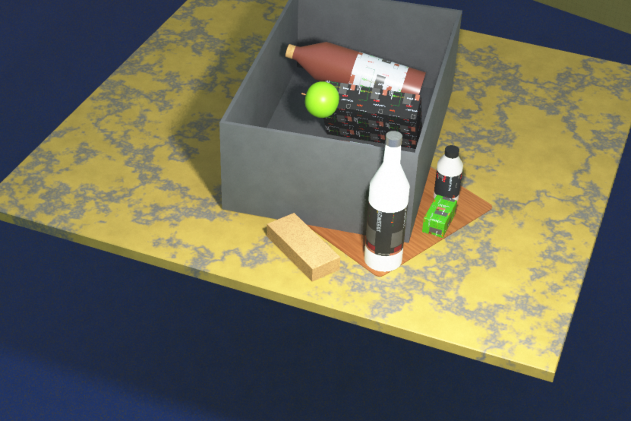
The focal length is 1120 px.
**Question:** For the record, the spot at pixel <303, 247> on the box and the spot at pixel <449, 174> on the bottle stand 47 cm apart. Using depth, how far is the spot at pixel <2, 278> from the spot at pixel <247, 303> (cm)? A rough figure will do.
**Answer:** 98

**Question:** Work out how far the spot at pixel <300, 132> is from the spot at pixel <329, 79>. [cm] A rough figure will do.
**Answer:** 21

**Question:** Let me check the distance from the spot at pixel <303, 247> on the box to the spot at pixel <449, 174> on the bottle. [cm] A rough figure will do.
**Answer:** 47

